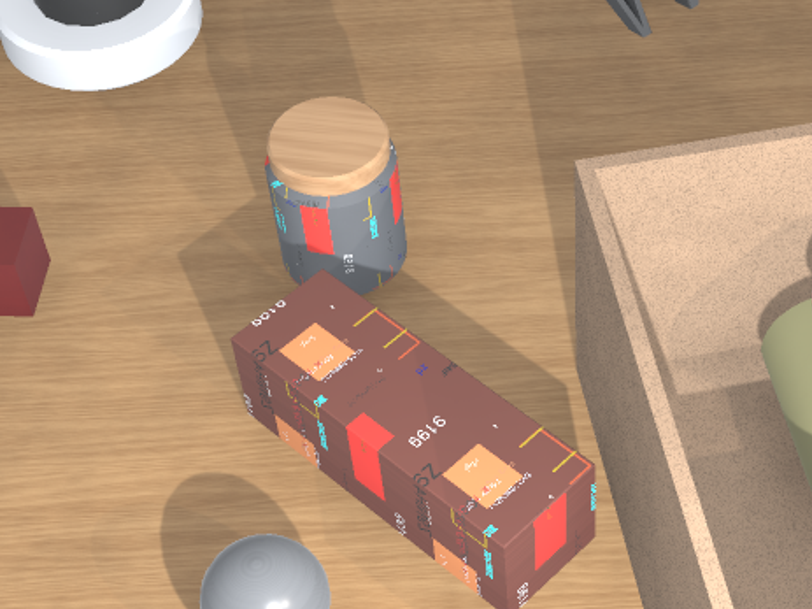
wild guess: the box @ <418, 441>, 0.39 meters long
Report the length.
Around 0.218 meters long.
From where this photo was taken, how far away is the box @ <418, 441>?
Estimated at 0.945 meters.
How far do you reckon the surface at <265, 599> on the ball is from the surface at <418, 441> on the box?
Close to 0.117 meters.
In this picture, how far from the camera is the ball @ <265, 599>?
It's about 0.895 meters away.
